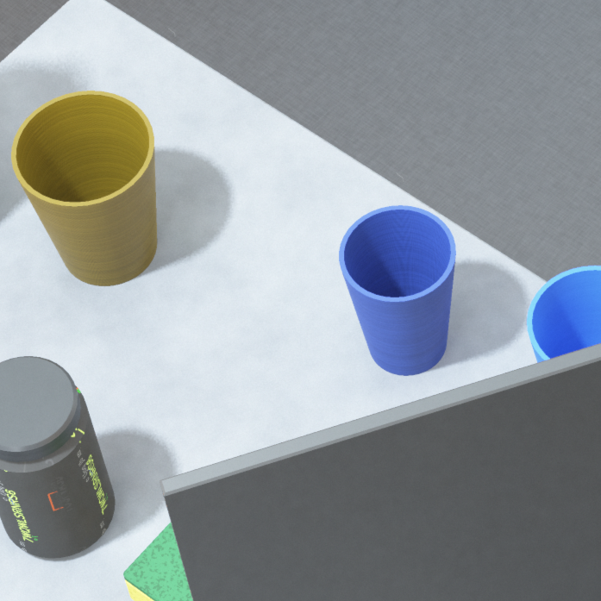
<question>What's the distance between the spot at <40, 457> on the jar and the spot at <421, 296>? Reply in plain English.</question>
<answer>Straight-line distance, the spot at <40, 457> on the jar to the spot at <421, 296>: 9.4 in.</answer>
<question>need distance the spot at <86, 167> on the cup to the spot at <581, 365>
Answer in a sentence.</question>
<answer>A string stretched from the spot at <86, 167> on the cup to the spot at <581, 365> would measure 24.6 in.</answer>
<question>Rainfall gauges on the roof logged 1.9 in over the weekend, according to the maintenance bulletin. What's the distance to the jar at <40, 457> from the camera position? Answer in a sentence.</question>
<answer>The z-distance from the camera to the jar at <40, 457> is 58.1 in.</answer>
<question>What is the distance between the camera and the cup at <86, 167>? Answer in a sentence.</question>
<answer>The cup at <86, 167> has a depth from the camera of 65.9 in.</answer>
